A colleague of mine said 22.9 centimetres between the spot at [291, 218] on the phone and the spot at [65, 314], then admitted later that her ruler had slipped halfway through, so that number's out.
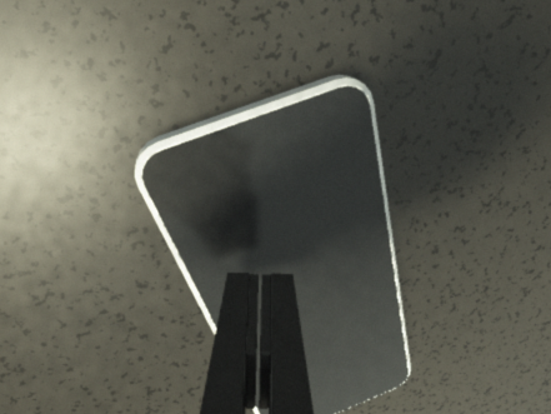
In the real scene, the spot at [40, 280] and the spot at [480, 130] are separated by 16 centimetres, point to point.
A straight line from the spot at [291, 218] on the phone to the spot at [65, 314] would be 8.5 centimetres long.
